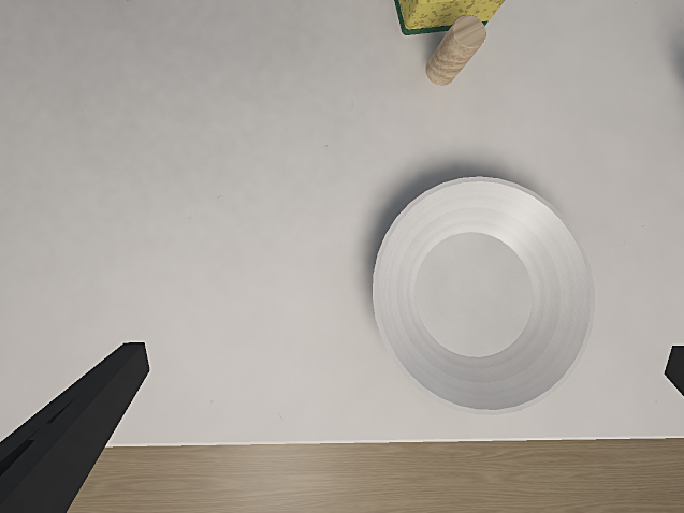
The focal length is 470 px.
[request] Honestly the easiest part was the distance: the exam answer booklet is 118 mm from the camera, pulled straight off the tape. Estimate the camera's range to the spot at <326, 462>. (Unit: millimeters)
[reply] ~1187 mm
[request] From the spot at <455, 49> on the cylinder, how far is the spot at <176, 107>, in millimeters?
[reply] ~169 mm
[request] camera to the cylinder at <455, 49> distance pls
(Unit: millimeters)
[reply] ~275 mm
